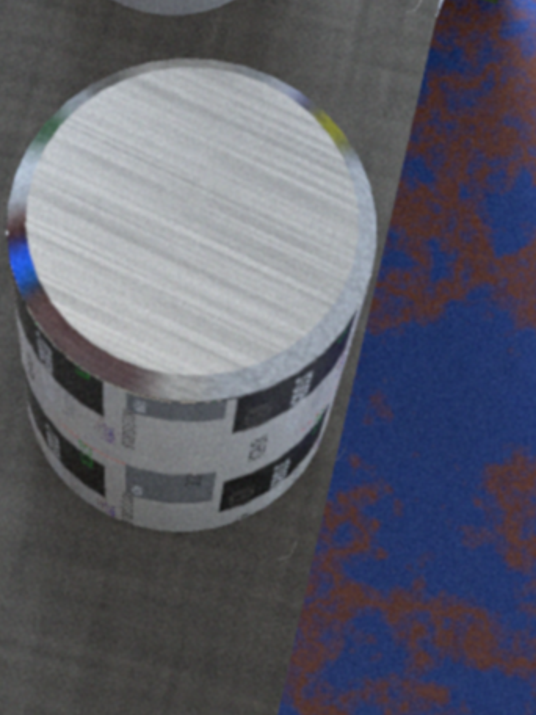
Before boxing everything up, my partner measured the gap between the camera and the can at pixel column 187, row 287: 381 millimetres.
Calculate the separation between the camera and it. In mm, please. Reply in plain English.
It's 381 millimetres away.
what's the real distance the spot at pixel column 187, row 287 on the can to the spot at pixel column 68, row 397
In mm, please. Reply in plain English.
I get 37 millimetres.
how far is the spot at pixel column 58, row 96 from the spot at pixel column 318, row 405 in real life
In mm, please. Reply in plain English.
I get 119 millimetres.
